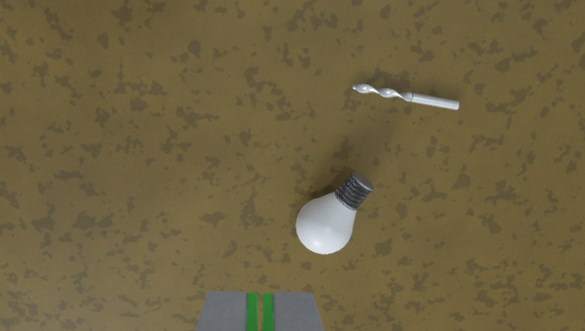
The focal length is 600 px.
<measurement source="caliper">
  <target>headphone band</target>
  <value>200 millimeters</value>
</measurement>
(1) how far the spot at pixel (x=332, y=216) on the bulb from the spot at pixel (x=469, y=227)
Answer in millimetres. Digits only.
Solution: 99
